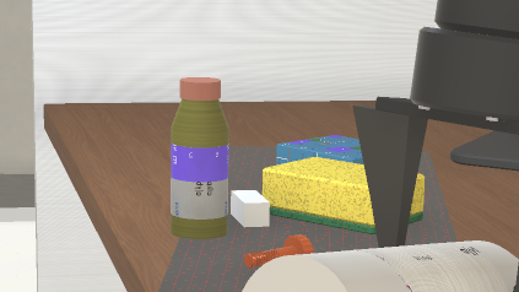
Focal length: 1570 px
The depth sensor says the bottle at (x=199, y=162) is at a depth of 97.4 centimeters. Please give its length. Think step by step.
Distance from the camera = 97.4 cm (your figure)
Edges: (199, 77), (199, 238)
Size in the image = 238 - 77 = 161 px
True size = distance from the camera * size in the image / focal length = 97.4 * 161 / 1570 = 10.0 cm
